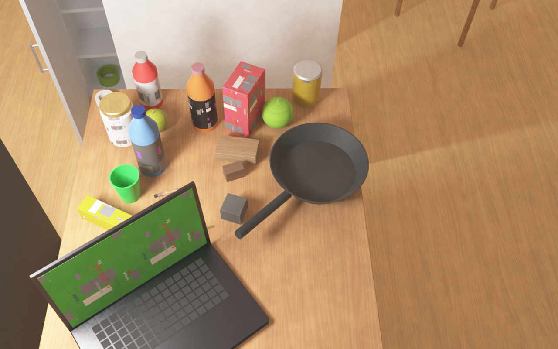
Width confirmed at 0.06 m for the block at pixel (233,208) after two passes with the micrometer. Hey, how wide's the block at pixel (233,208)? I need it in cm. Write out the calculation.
Real span ≈ 6.0 cm (from the question)
So the width is 6.0 cm.
